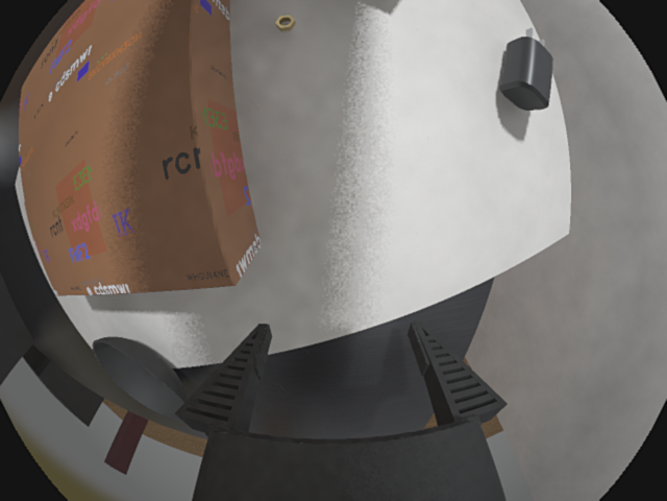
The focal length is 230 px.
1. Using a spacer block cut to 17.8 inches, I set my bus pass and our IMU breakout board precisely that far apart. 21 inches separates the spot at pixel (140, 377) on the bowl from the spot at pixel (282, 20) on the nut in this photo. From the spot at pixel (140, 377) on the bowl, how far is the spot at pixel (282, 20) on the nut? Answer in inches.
21 inches
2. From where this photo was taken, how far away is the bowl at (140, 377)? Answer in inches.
about 10.2 inches
